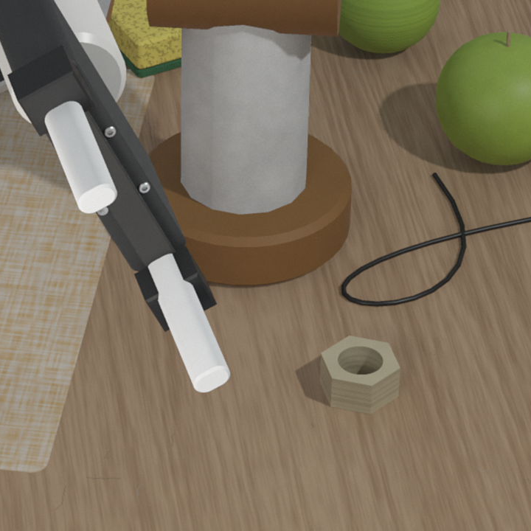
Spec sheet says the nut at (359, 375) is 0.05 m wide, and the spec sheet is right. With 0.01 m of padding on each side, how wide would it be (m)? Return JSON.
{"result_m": 0.07}
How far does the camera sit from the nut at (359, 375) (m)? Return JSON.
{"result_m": 1.89}
